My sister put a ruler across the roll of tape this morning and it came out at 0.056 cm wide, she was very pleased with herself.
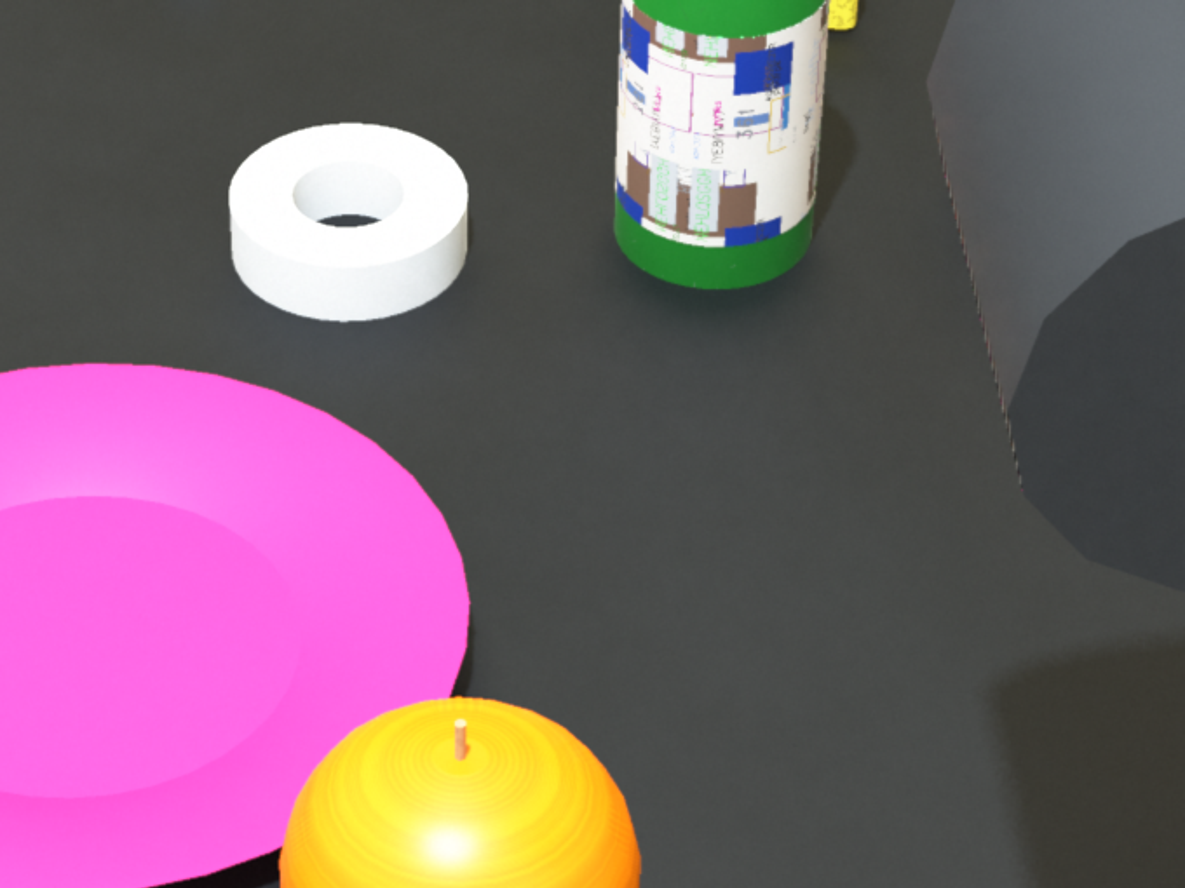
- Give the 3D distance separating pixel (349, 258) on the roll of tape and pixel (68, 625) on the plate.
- Around 15 cm.
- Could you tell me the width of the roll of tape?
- That 0.056 cm doesn't fit this picture. I'd estimate 6.5 cm.
